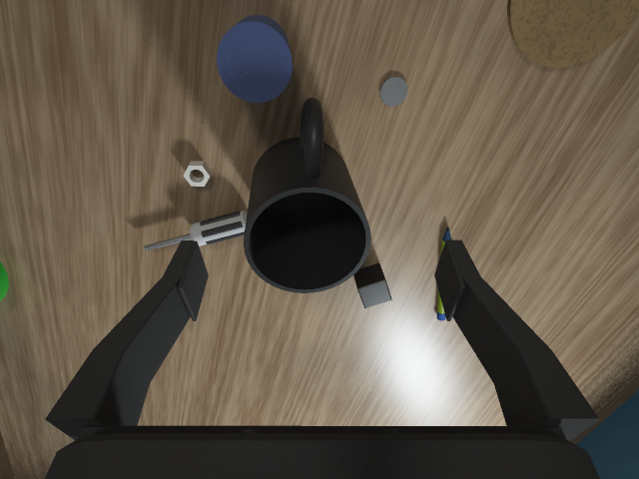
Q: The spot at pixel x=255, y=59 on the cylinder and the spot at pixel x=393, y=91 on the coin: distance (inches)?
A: I get 4.2 in.
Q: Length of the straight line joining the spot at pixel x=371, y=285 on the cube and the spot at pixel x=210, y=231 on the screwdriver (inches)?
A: Straight line: 5.5 in.
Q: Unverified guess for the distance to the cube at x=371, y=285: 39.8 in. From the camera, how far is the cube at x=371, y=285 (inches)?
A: Depth: 12.5 in.
